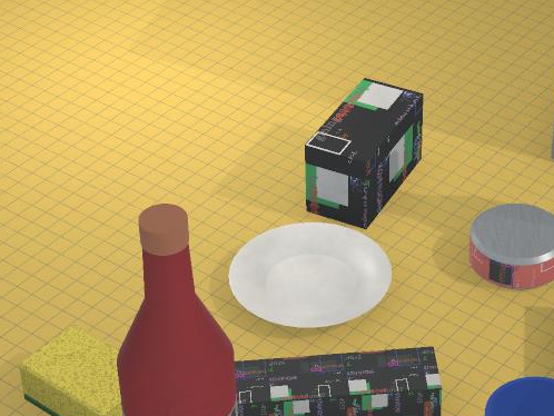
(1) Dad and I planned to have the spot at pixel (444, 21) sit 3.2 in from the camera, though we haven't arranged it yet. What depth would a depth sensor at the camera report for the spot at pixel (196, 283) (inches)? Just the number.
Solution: 55.7
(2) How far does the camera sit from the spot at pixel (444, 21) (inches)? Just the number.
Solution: 68.7
